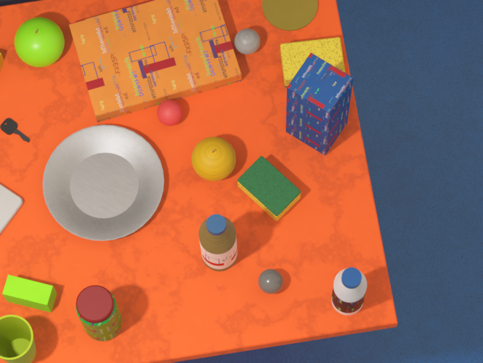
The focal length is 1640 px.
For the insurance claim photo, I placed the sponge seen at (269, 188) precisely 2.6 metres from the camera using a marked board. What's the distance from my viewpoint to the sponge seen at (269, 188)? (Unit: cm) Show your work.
Depth = 260.0 cm (as stated)
There's nothing to calculate: the depth is 260.0 cm.
